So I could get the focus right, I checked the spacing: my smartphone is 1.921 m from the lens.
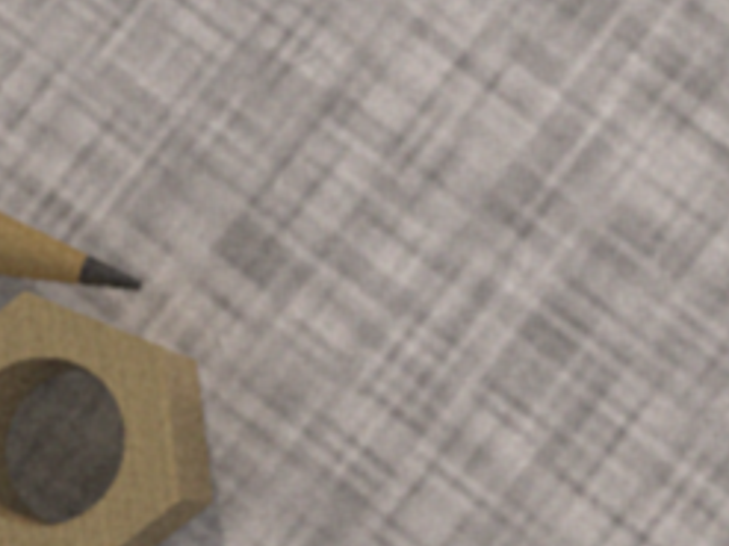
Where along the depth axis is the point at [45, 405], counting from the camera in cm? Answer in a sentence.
The depth is 29.6 cm.
